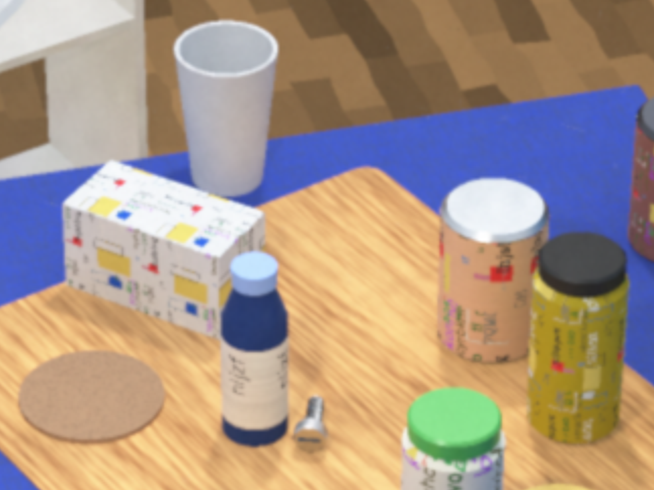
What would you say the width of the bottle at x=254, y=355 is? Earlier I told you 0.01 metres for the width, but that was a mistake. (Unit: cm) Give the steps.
Depth ≈ 229.2 cm
Endpoints: (221, 350), (288, 350)
Size in the image = 288 - 221 = 67 px
Focal length ≈ 3490 px
Physical size = depth * size in the image / focal length = 229.2 * 67 / 3490 = 4.4 cm
